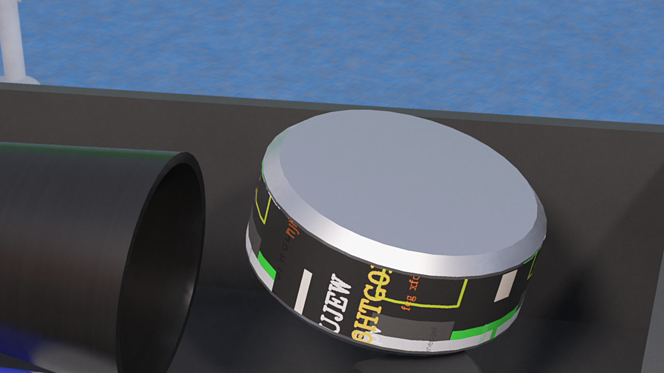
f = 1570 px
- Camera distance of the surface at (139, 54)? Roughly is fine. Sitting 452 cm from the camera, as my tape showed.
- 452 cm.
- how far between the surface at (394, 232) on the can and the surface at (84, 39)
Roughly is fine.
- About 423 cm.
